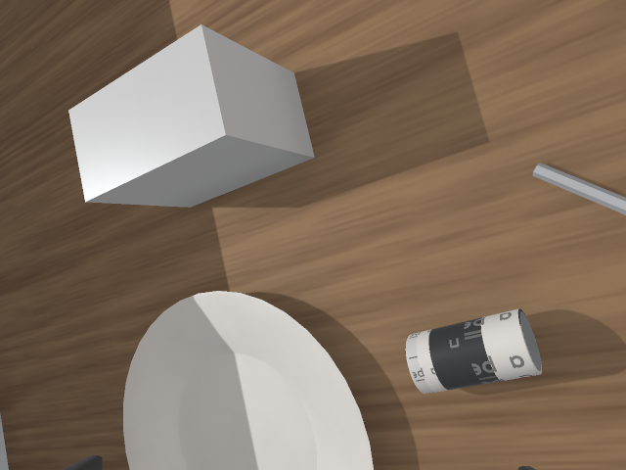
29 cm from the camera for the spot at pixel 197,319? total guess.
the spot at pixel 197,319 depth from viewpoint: 35.8 cm
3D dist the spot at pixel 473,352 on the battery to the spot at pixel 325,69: 19.8 cm
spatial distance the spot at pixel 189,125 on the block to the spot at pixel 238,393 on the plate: 19.8 cm
